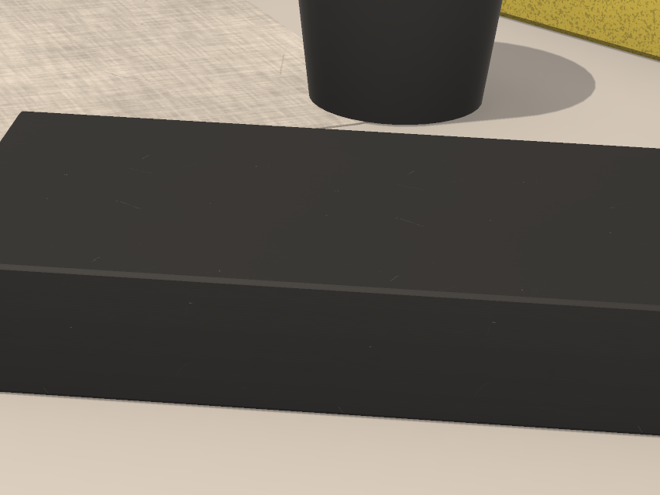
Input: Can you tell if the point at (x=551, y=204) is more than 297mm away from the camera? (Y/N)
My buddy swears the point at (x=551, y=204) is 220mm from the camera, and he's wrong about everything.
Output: Y
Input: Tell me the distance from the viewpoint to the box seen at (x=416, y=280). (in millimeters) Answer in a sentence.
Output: The depth of the box seen at (x=416, y=280) is 394mm.
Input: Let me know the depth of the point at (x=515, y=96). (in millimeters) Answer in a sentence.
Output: Measured from the camera, the point at (x=515, y=96) is 579mm away.
